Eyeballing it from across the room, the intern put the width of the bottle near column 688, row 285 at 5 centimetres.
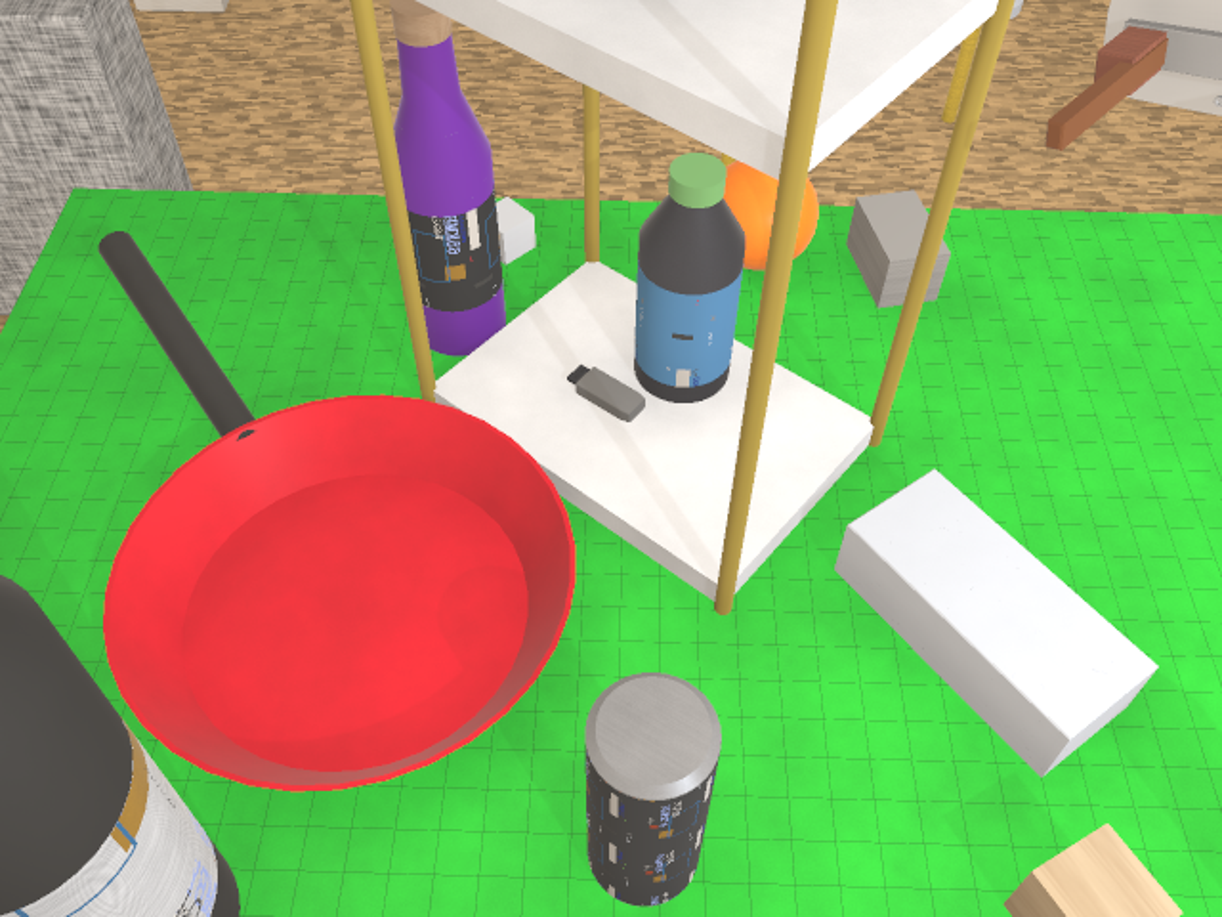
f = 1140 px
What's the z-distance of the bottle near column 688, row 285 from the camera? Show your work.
Real size ≈ 5.6 cm
Edges: (639, 275), (740, 280)
Size in pixels = √((740 − 639)² + (280 − 275)²) = 101 px
Distance from the camera = focal length × real size / size in pixels = 1140 × 5.6 / 101 = 63.2 cm
